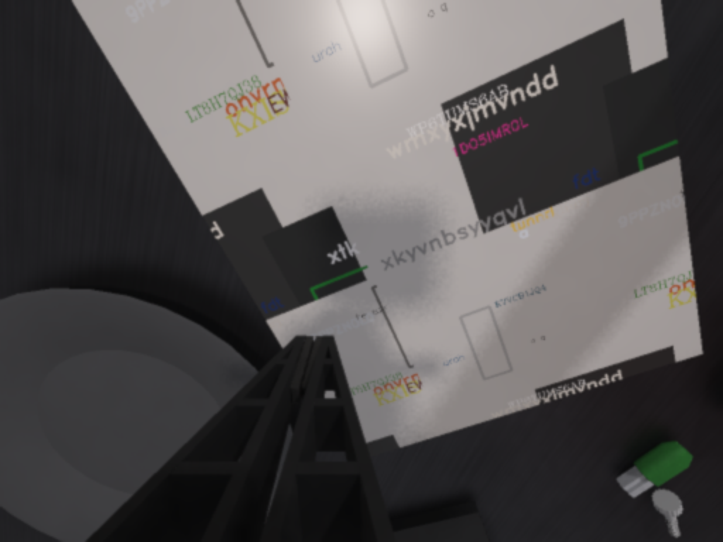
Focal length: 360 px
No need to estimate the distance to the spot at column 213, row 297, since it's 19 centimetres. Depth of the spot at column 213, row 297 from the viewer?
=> It's 19 centimetres away.
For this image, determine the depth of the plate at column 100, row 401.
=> The camera is 21.2 centimetres from the plate at column 100, row 401.
